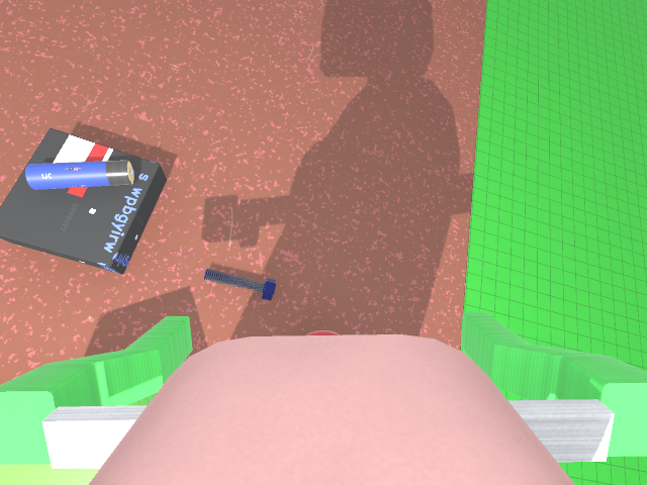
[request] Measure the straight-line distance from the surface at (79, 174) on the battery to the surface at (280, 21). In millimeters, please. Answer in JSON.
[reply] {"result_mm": 216}
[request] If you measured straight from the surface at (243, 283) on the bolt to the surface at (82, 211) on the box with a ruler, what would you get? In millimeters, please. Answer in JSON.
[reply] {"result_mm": 102}
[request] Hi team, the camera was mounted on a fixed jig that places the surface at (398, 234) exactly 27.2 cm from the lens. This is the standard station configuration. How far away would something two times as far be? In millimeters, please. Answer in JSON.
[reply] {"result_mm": 544}
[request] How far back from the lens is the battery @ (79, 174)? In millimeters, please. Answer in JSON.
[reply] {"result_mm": 193}
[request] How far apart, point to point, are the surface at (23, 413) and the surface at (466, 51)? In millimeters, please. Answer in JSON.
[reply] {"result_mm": 415}
